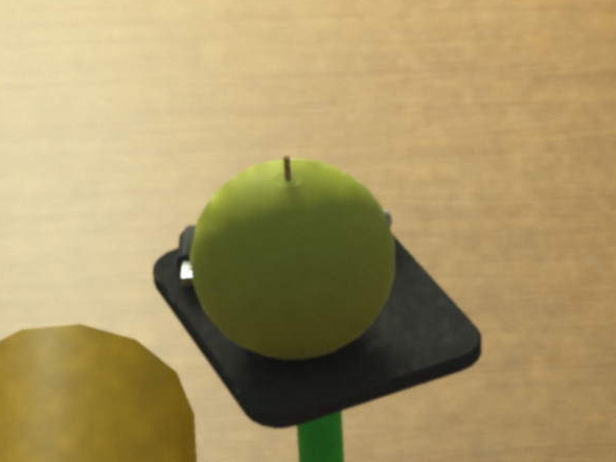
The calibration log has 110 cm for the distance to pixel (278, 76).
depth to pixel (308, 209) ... 62.9 cm
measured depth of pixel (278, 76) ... 110 cm
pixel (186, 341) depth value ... 92 cm
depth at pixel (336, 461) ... 71.5 cm
